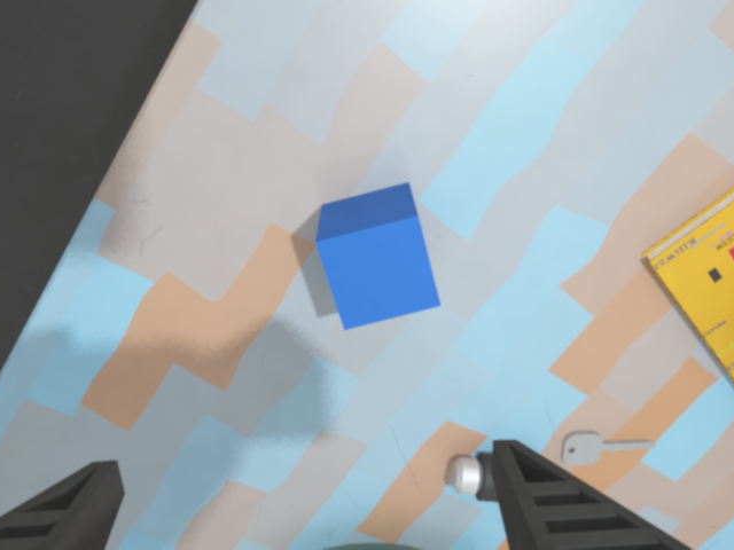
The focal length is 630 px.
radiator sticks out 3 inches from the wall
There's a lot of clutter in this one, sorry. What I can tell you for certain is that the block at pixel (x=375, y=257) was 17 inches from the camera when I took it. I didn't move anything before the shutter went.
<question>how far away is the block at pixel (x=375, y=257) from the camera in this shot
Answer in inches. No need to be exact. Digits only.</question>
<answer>17</answer>
